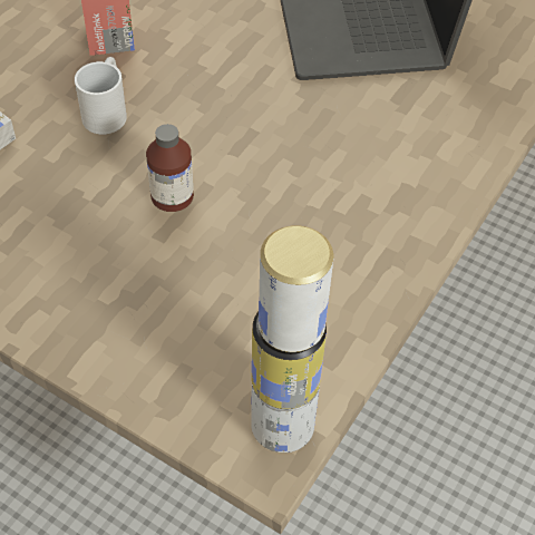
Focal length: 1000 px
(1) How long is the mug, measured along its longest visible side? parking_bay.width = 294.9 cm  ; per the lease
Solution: Approx. 10 cm.
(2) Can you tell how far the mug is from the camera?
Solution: Approx. 140.1 cm.
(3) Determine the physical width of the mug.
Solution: Approx. 6.4 cm.
